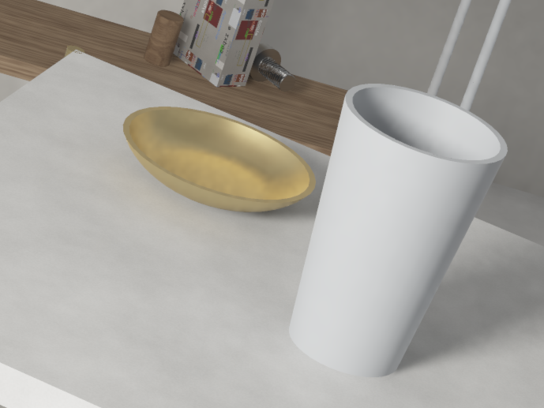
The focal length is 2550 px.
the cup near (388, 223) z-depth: 39.7in.
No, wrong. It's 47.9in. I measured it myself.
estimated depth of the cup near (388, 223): 47.9in.
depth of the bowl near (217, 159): 56.6in.
